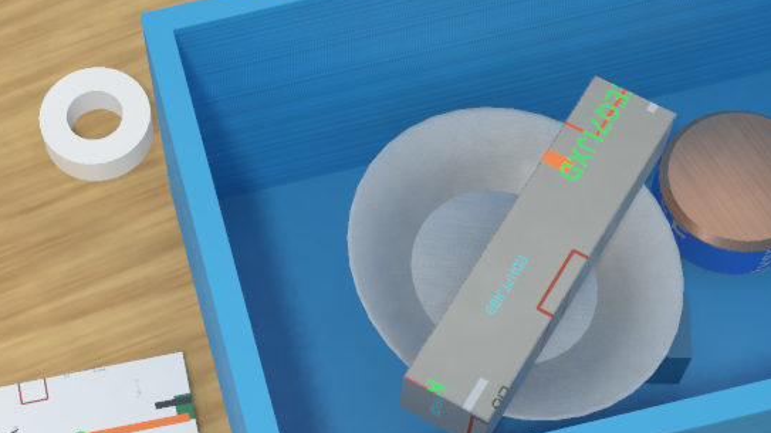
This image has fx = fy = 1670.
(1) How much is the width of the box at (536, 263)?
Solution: 47 millimeters.
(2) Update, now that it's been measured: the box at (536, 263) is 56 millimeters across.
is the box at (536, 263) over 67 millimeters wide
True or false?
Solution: False.
